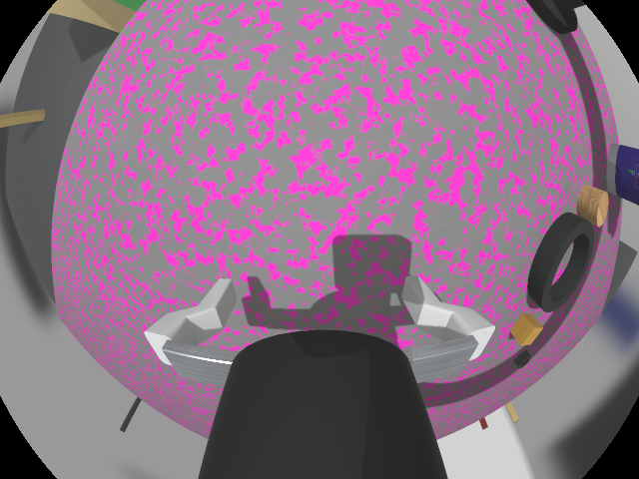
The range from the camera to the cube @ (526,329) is 14.6 cm.
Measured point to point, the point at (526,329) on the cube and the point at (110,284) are 45.3 cm apart.
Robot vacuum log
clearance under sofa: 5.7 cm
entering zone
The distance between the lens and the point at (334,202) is 12.5 cm.
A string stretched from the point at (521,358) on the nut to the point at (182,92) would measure 46.2 cm.
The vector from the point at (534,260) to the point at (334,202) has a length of 19.2 cm.
